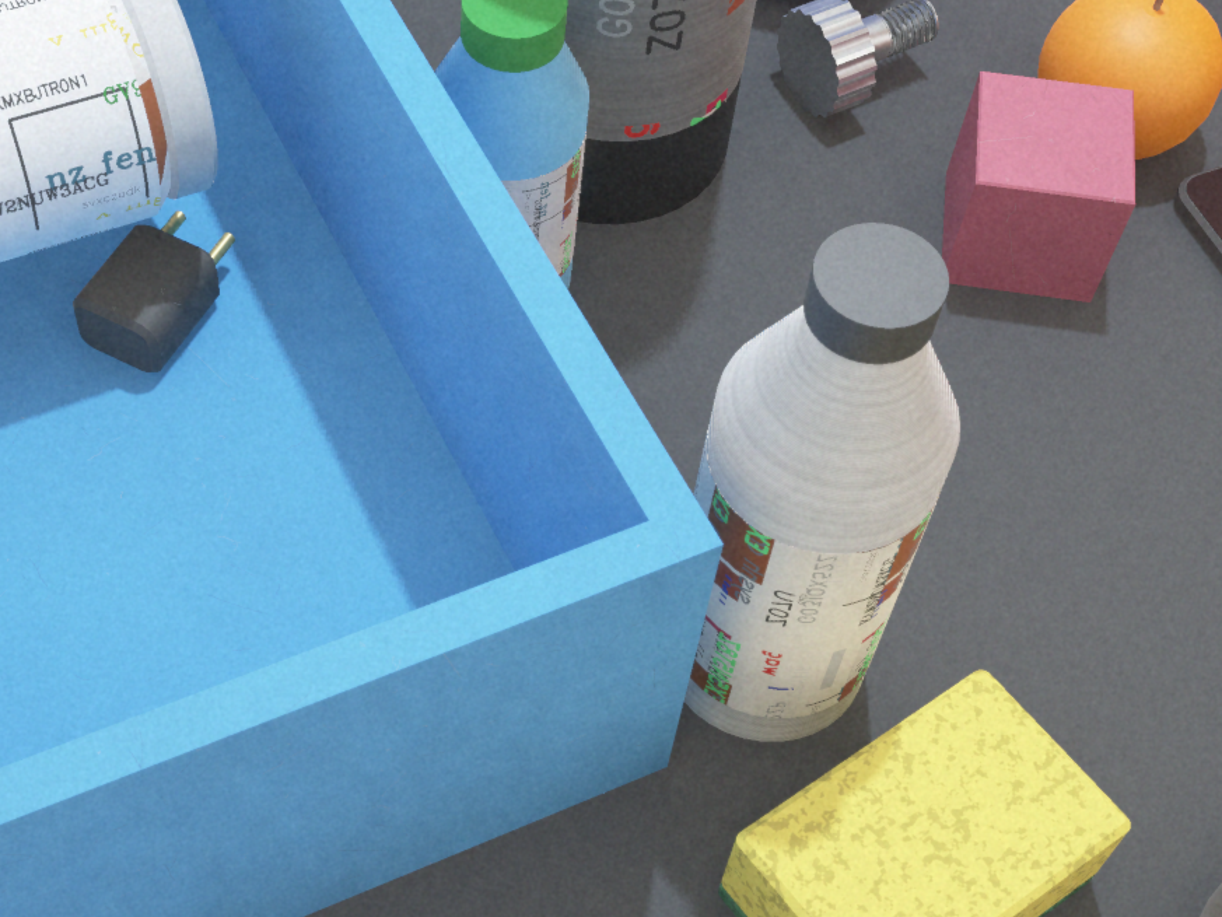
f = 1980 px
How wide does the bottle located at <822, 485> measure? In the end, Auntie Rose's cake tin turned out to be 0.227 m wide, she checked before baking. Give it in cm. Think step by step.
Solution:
Depth ≈ 48.2 cm
Edge pixels: (706, 436), (926, 524)
Size in the image = √((926 - 706)² + (524 - 436)²) = 237 px
True size = depth × size in the image / focal length = 48.2 × 237 / 1980 = 5.8 cm
